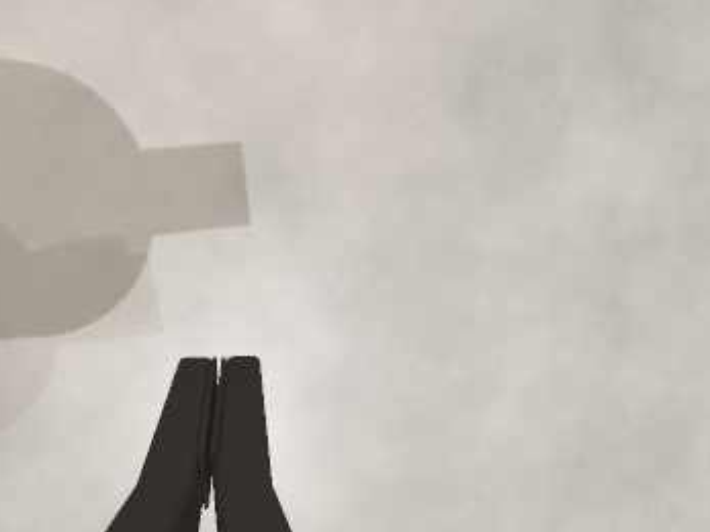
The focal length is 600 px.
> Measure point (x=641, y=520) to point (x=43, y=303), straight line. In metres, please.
0.242 m
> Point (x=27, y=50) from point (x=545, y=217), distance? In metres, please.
0.181 m
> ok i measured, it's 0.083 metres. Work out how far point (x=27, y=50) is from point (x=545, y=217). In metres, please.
0.083 m
